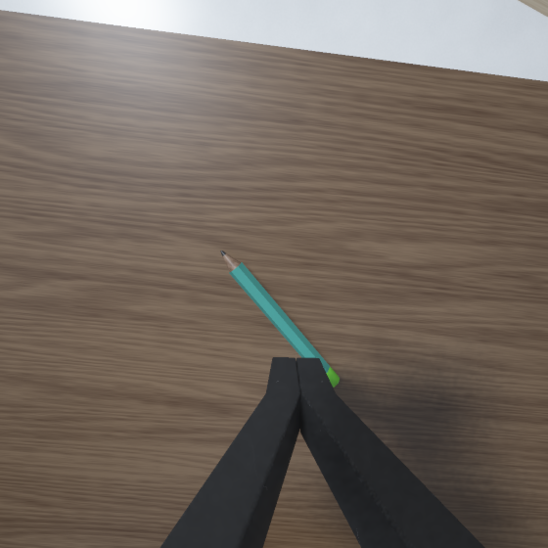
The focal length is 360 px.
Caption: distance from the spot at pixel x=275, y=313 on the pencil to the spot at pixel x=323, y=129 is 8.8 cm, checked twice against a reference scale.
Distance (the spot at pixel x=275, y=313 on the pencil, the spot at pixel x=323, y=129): 8.8 cm
